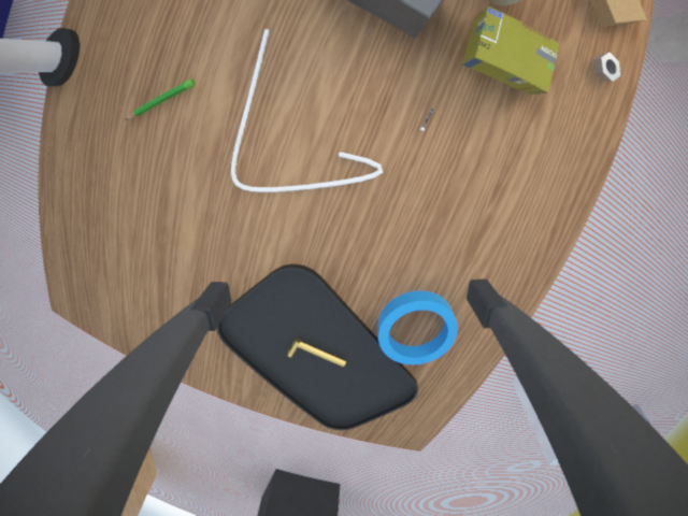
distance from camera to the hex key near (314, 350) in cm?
41.4cm
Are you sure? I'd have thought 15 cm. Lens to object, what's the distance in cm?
41.4cm
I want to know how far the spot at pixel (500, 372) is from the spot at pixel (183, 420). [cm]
197cm
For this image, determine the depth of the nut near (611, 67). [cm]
23.8cm
